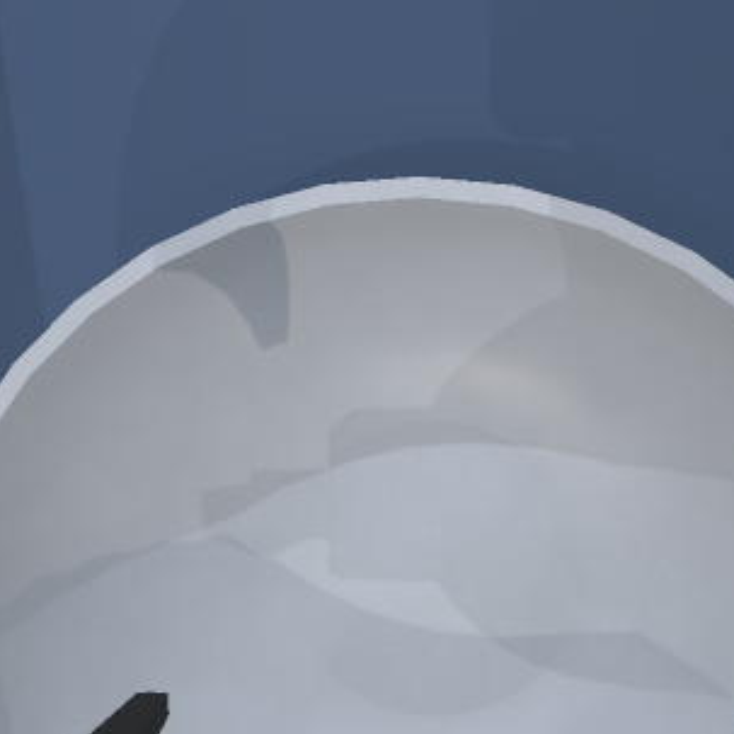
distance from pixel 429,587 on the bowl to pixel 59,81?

about 5 inches

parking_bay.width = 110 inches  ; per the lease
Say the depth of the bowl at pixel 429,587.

about 7 inches

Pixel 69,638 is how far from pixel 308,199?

about 4 inches

